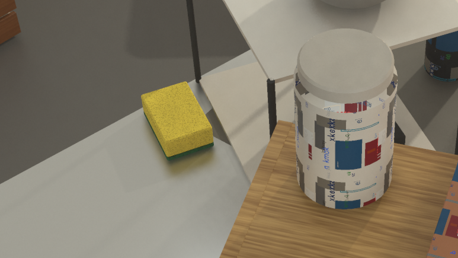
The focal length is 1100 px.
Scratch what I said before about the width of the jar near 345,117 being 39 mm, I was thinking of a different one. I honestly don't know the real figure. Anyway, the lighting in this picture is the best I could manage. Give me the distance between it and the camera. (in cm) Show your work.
Actual size ~ 8.3 cm
Opposite edges: (295, 118), (394, 118)
Size in the image = 394 - 295 = 99 px
Distance from the camera = focal length * actual size / size in the image = 1100 * 8.3 / 99 = 92.2 cm
